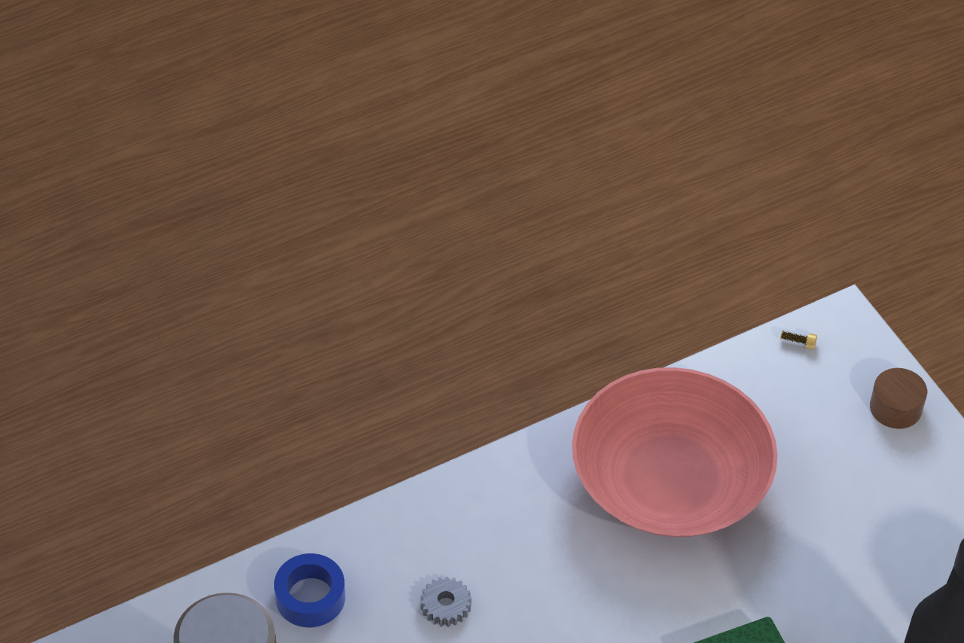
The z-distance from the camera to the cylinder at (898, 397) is 1.78 metres.
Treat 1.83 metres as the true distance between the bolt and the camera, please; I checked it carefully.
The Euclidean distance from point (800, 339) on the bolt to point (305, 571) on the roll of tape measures 0.43 metres.
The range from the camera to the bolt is 1.83 metres.
